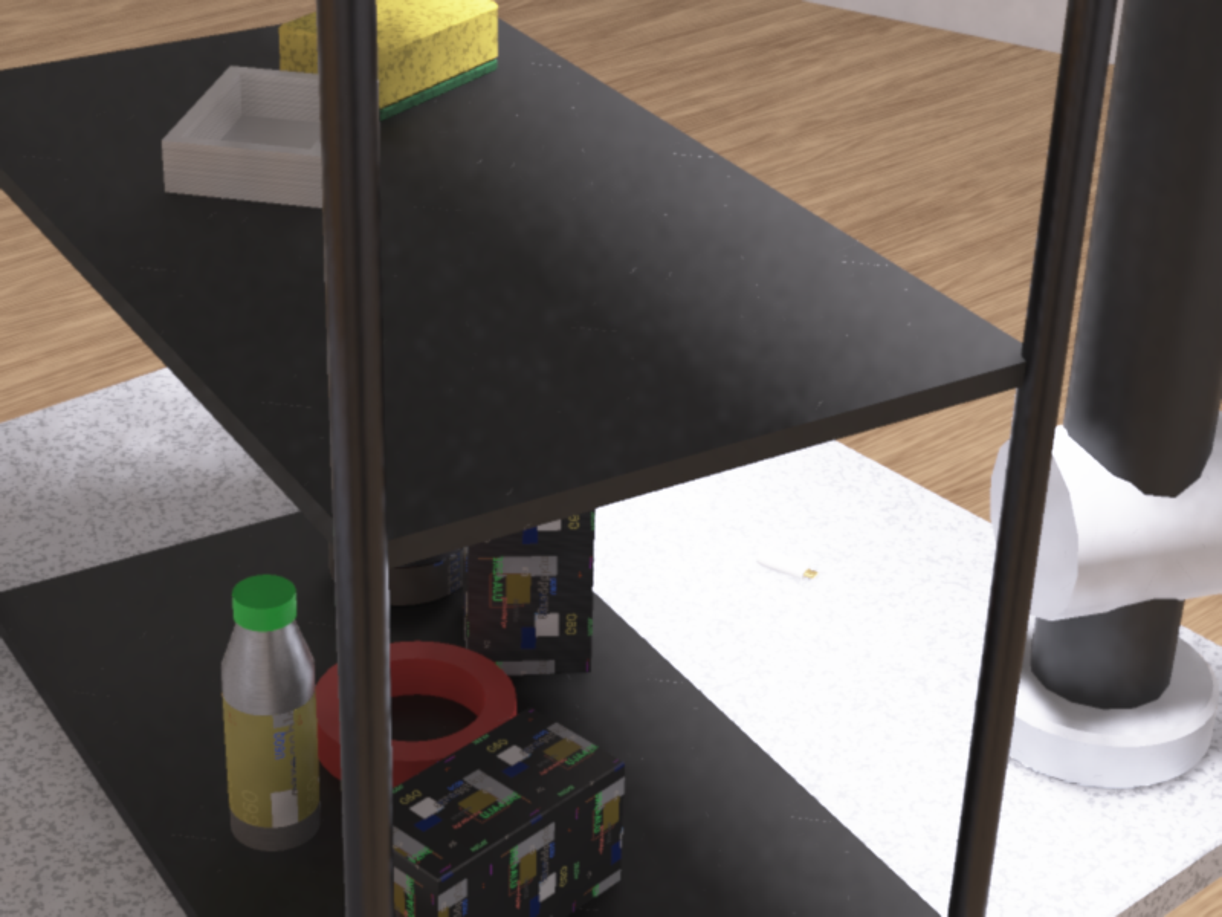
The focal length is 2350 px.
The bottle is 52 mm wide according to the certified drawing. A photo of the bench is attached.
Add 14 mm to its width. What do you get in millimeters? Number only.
66

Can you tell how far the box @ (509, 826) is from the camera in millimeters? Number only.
1294

